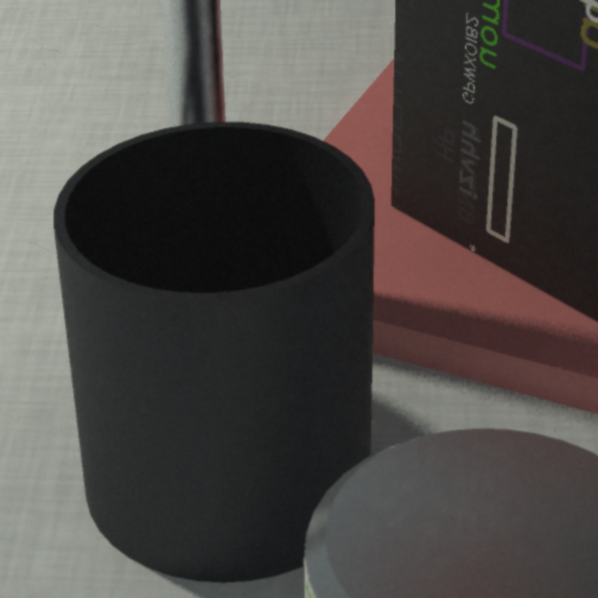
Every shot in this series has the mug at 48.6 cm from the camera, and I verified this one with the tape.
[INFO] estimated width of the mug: 8.6 cm
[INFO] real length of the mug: 13.7 cm
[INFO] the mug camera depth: 48.6 cm
